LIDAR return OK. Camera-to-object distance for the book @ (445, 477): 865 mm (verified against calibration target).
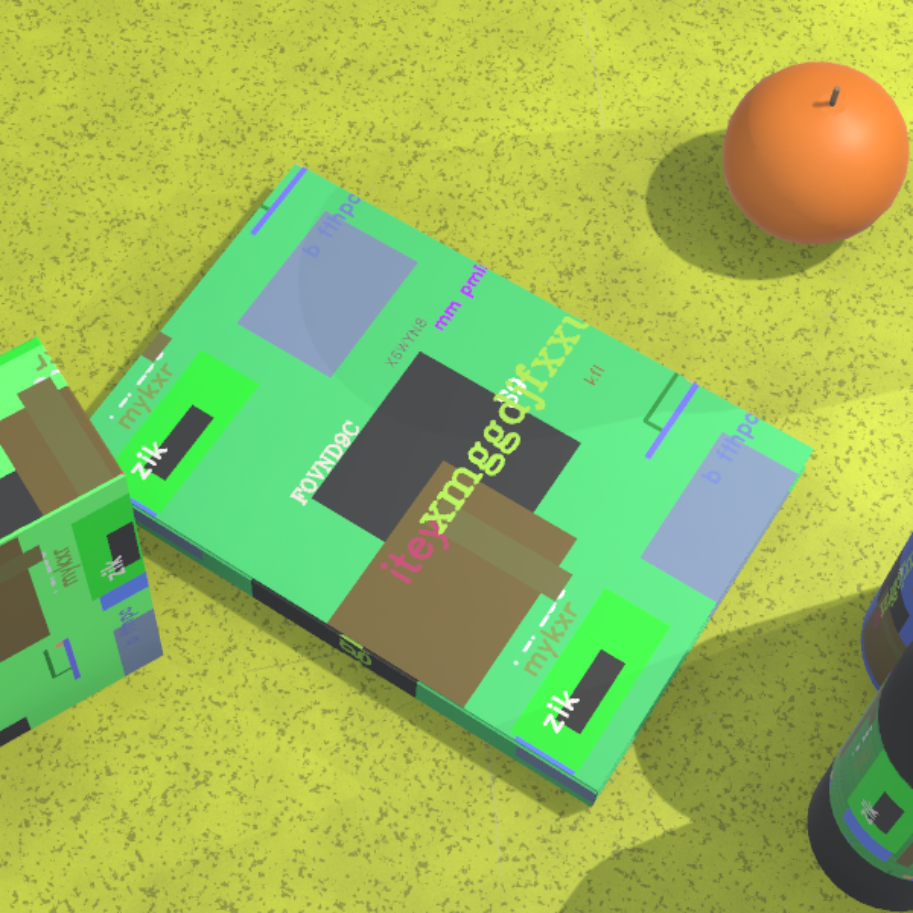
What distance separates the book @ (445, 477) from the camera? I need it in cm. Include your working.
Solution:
Depth = 86.5 cm (given)
Answer: 86.5 cm
